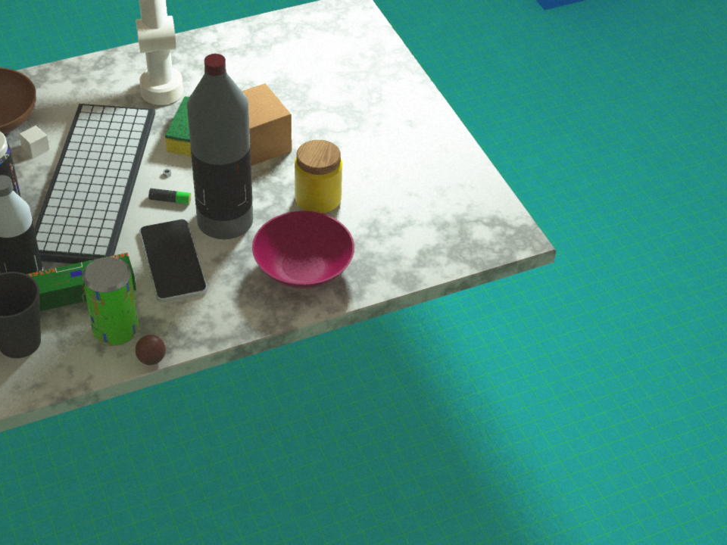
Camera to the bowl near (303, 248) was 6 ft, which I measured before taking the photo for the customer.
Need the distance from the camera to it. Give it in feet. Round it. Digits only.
6

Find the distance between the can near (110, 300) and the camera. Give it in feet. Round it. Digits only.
5

